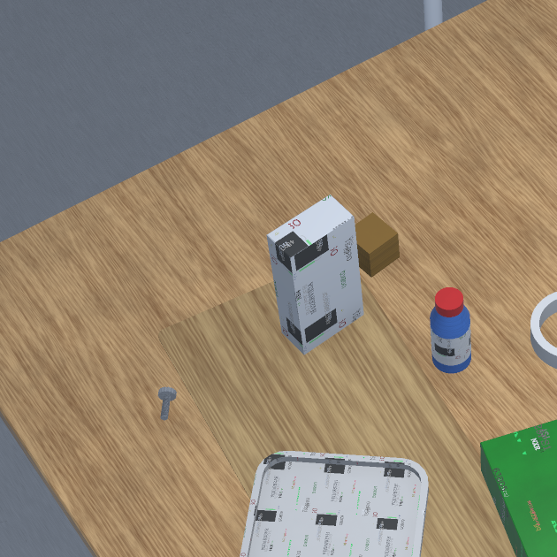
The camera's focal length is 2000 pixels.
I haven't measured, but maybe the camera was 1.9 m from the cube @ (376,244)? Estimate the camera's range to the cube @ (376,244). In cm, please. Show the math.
Physical size ≈ 4.8 cm
Opposite edges: (358, 254), (392, 229)
Apparent size = √((392 − 358)² + (254 − 229)²) = 42 px
Depth = focal length × physical size / apparent size = 2000 × 4.8 / 42 = 228.6 cm
